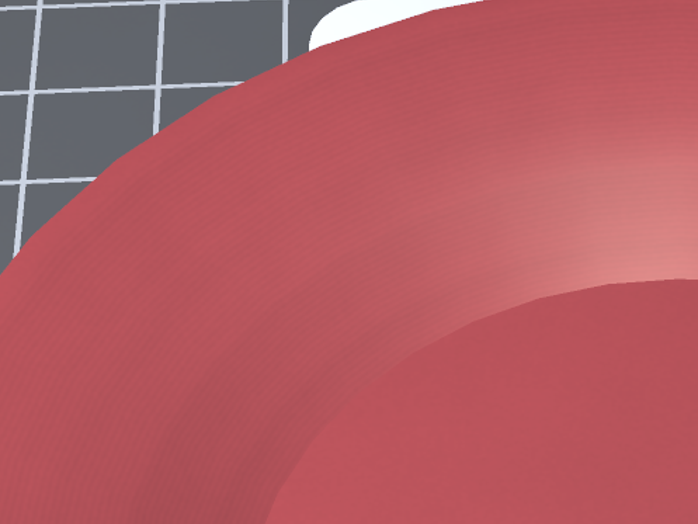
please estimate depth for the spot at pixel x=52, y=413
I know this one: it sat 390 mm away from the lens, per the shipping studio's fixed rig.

390 mm

